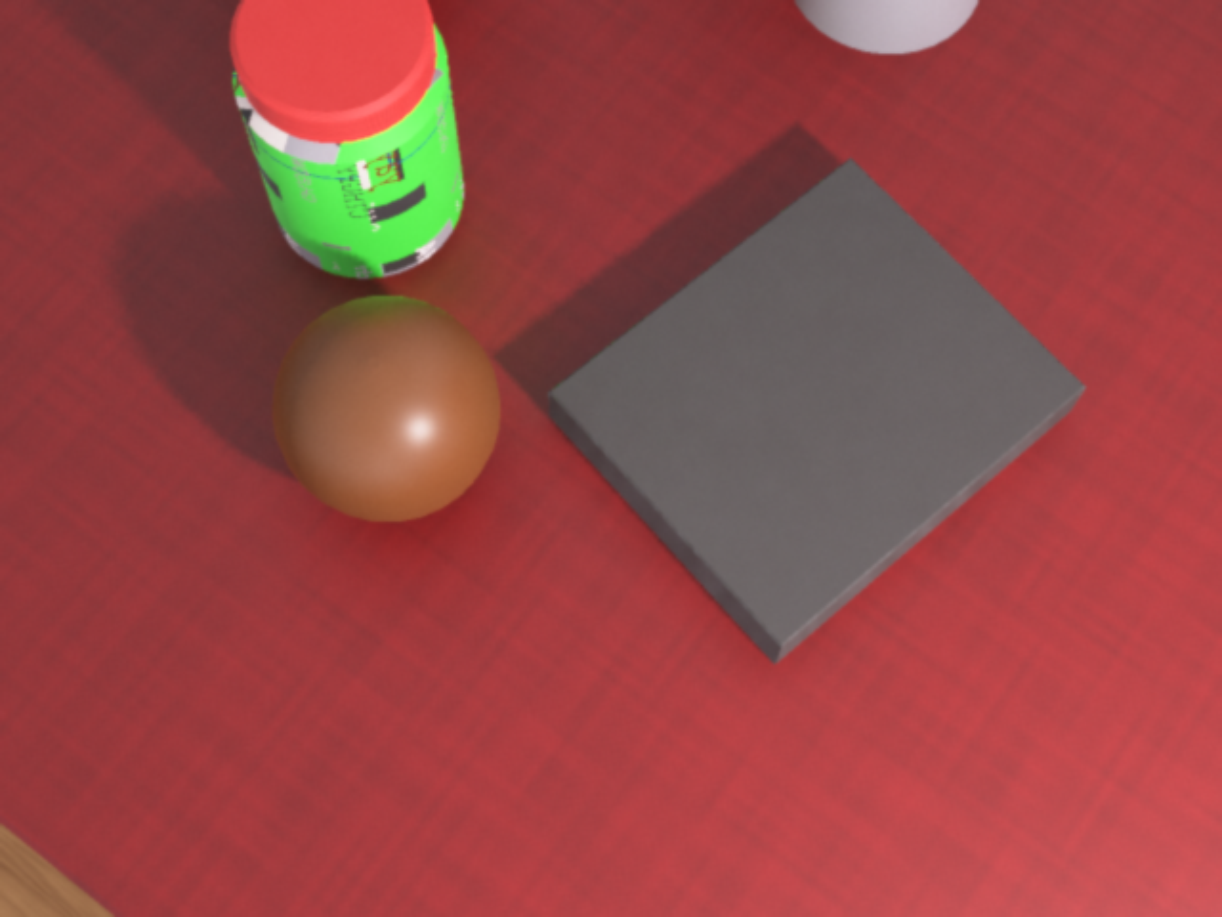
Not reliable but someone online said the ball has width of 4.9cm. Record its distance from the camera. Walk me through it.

True size ~ 6.5 cm
Edge pixels: (272, 408), (499, 408)
Size in the image = 499 - 272 = 227 px
Focal length ~ 1790 px
Depth = focal length * true size / size in the image = 1790 * 6.5 / 227 = 51.3 cm
